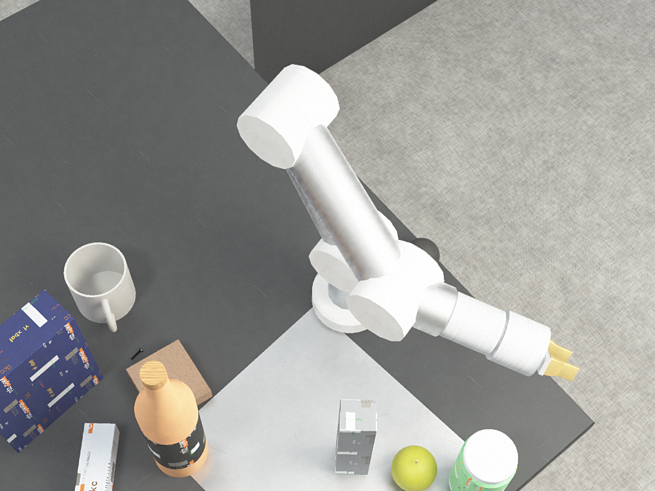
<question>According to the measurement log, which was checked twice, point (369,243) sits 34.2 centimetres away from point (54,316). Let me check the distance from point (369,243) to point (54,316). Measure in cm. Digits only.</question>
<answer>34.2</answer>
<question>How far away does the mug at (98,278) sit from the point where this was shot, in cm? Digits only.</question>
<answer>124.9</answer>
